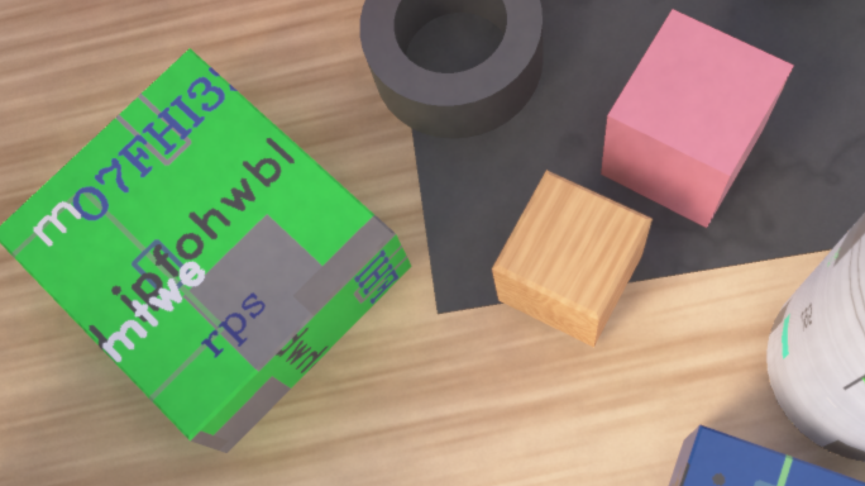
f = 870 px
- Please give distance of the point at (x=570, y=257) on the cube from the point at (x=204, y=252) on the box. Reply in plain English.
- It comes to 0.095 m.
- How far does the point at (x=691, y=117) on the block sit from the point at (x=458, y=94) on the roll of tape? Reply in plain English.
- That's roughly 0.064 m.
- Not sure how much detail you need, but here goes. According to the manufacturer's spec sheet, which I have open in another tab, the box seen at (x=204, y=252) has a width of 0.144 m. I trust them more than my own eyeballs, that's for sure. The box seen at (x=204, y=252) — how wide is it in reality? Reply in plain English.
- 0.144 m
